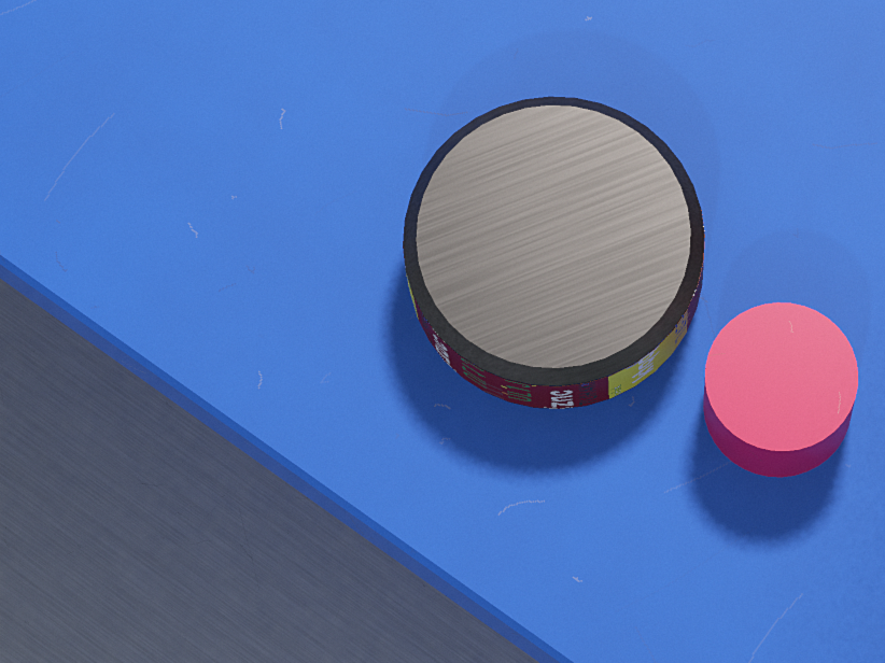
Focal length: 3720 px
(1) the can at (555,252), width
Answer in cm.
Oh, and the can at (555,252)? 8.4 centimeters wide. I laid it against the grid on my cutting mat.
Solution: 8.4 centimeters
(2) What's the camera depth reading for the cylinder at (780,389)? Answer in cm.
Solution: 103.4 centimeters
